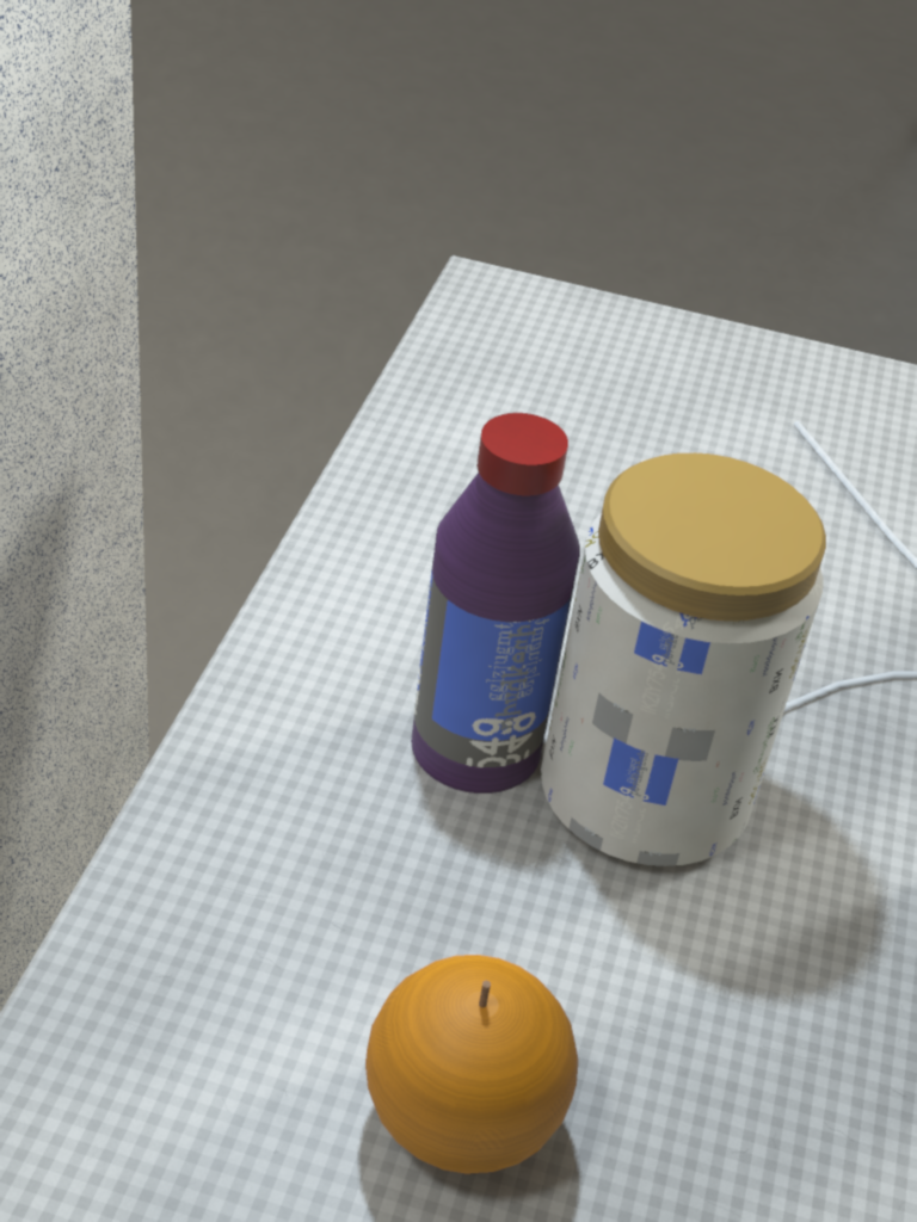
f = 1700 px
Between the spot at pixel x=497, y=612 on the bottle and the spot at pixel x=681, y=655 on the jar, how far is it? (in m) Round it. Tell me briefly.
About 0.07 metres apart.
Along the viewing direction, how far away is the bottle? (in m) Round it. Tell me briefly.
0.59 metres.
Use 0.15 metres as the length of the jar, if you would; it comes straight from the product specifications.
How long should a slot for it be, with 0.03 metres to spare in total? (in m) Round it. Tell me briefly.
That would be 0.18 metres.
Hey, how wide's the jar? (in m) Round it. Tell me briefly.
0.08 metres wide.
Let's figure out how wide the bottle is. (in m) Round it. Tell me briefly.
0.05 metres wide.
